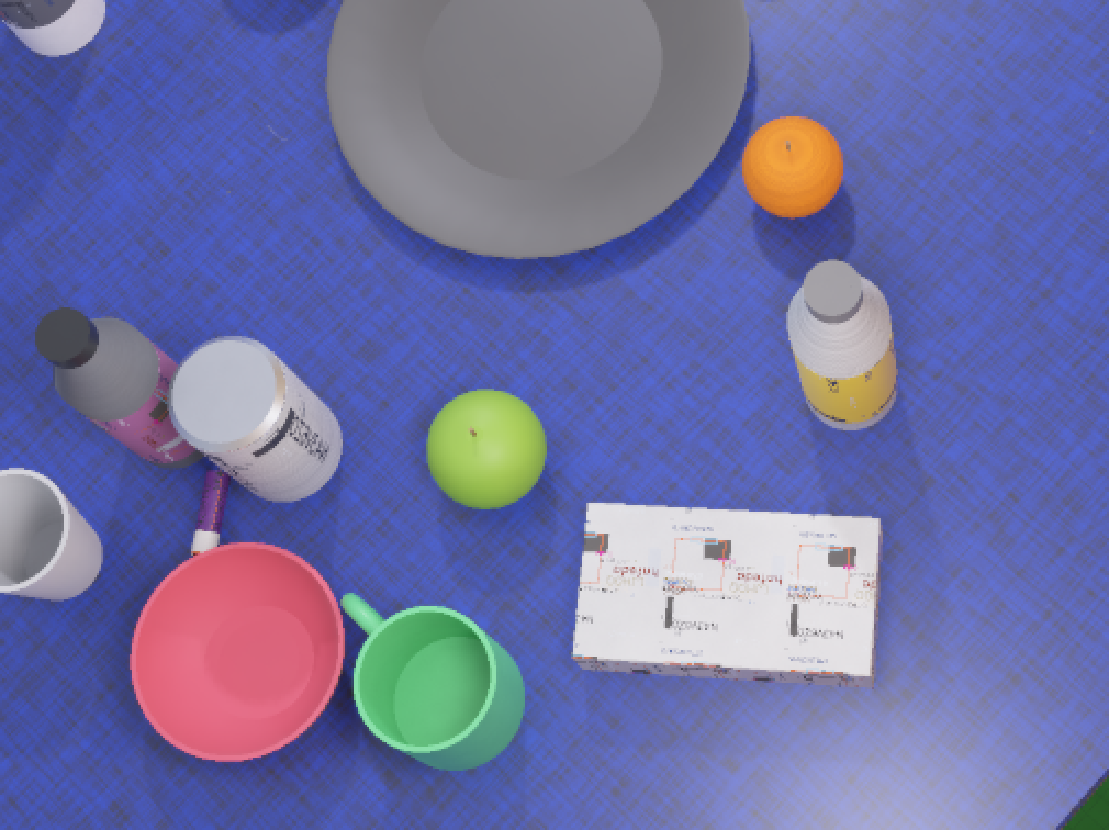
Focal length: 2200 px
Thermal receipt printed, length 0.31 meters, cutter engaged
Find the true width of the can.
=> 0.064 meters
